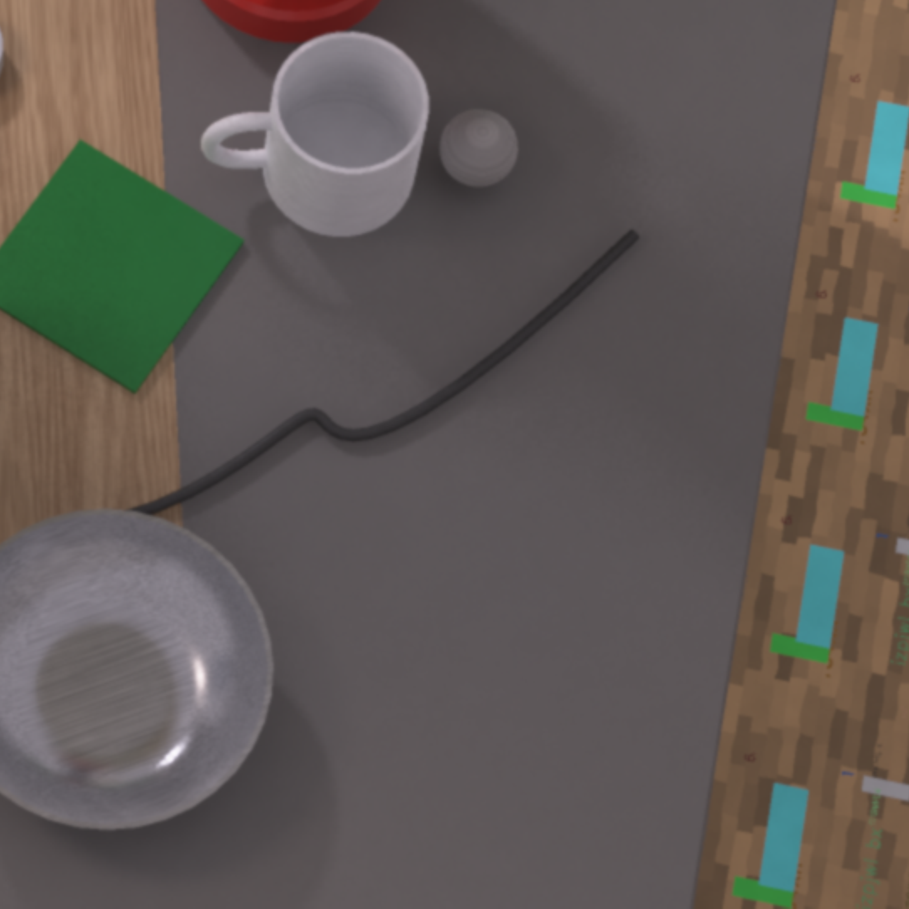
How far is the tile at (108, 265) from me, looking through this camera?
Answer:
2.23 metres.
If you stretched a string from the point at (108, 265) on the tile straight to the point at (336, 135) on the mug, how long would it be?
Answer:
0.15 metres.
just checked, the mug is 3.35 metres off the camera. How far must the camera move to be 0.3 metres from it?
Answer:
3.05 metres.
